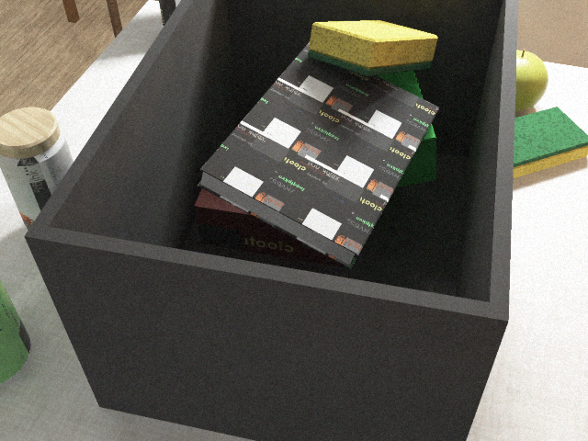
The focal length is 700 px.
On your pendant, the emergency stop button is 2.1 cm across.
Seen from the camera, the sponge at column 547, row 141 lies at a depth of 79.7 cm.
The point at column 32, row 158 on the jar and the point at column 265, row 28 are 27.8 cm apart.
